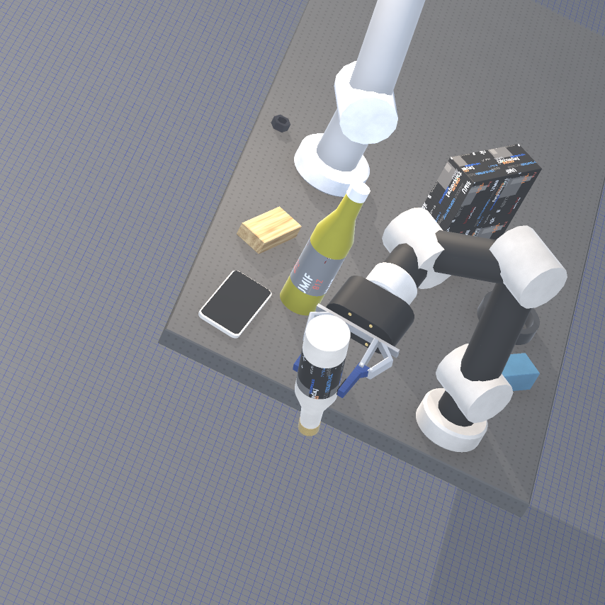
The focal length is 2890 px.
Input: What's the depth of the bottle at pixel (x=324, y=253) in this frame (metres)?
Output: 4.23
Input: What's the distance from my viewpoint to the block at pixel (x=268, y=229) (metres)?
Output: 4.38
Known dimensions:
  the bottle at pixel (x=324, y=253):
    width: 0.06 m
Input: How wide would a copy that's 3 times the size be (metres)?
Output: 0.18
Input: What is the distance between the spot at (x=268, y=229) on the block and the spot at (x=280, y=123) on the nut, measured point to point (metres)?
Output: 0.31
